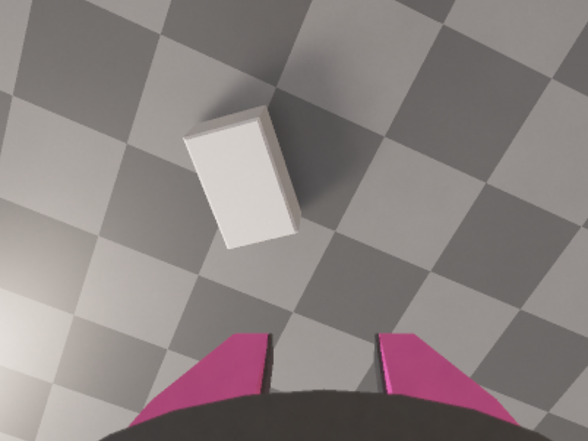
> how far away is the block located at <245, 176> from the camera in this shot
8 inches
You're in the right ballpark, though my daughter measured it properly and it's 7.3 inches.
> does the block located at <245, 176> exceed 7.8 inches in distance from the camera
no
